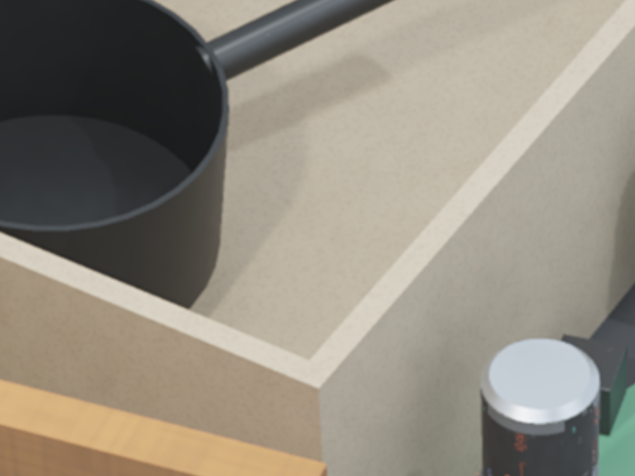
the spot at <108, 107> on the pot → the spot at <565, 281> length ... 0.26 meters
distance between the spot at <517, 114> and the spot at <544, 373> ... 0.35 meters
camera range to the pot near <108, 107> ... 2.25 meters
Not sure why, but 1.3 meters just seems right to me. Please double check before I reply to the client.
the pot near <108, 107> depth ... 2.25 meters
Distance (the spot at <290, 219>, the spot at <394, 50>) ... 0.14 meters
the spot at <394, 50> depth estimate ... 2.36 meters
